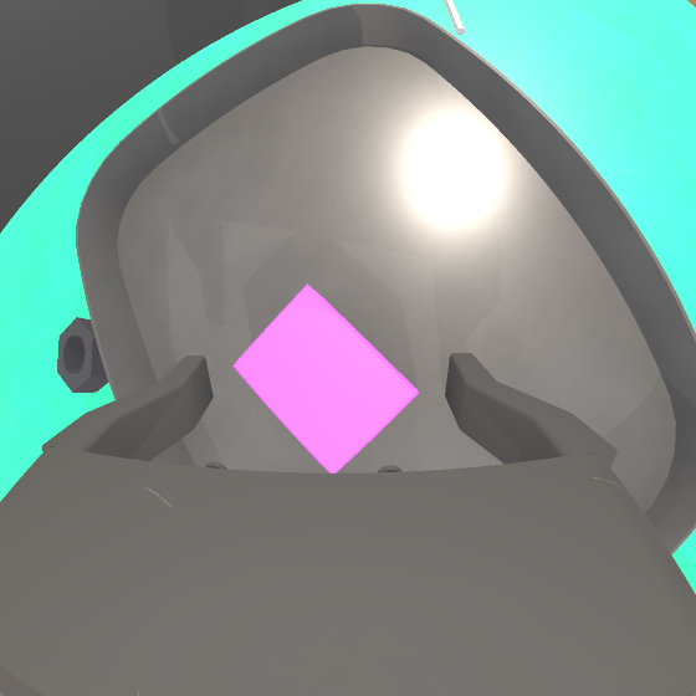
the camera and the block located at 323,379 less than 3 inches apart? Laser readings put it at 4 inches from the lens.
No

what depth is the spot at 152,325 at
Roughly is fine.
About 5 inches

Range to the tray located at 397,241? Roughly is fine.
About 5 inches

